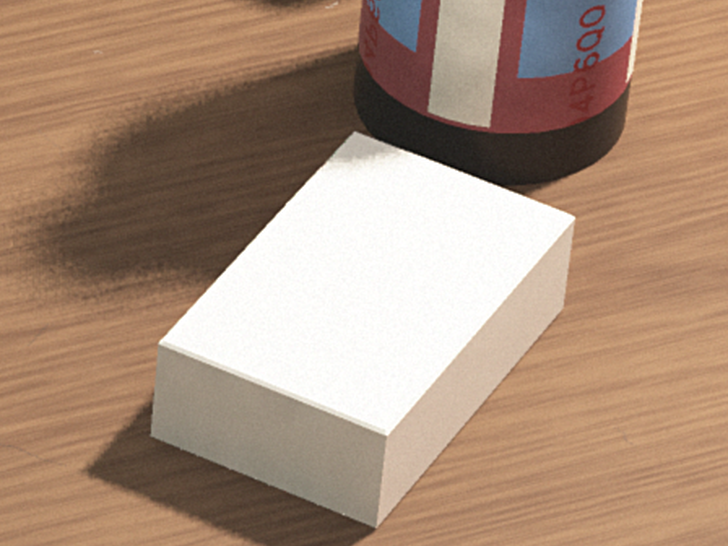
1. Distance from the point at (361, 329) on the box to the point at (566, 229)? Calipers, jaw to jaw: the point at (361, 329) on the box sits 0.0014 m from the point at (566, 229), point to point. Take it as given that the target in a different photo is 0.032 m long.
Roughly 0.06 m. The 0.0014 m figure must have the wrong number or unit.
